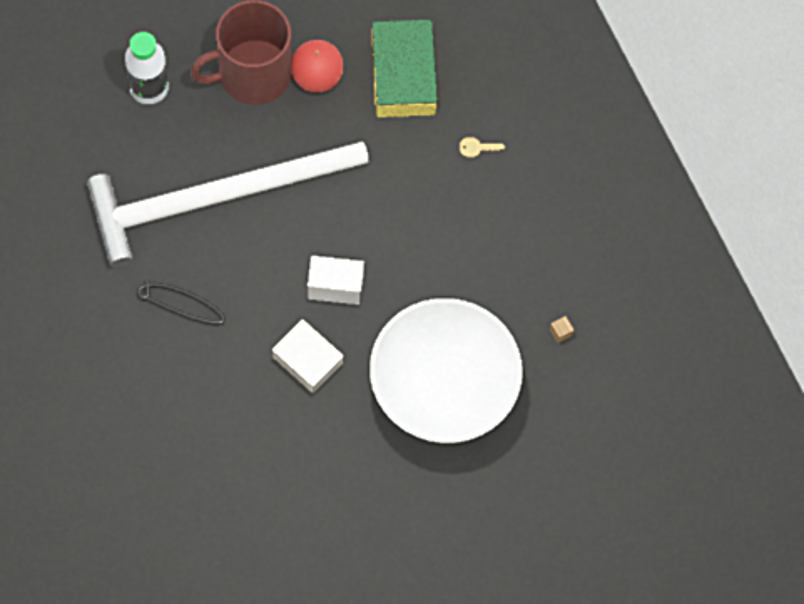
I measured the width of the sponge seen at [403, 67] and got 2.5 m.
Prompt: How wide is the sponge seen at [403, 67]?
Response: That 2.5 m doesn't fit this picture. I'd estimate 0.07 m.

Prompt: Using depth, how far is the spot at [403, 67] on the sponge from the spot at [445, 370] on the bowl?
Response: 0.38 m

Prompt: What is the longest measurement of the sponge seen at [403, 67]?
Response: 0.12 m

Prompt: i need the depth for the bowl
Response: 2.83 m

